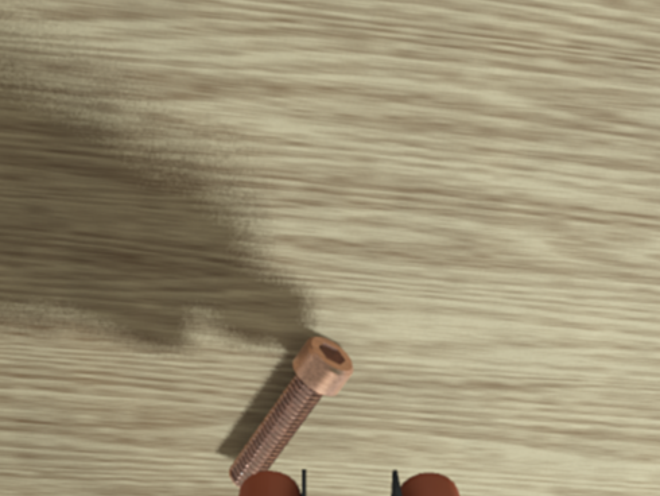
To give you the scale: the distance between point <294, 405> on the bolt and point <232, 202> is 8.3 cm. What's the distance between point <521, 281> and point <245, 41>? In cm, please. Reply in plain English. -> The direct distance between point <521, 281> and point <245, 41> works out to 13.9 cm.
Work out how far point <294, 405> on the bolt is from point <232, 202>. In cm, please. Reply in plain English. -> Taking depth into account, point <294, 405> on the bolt and point <232, 202> are 8.3 cm apart.
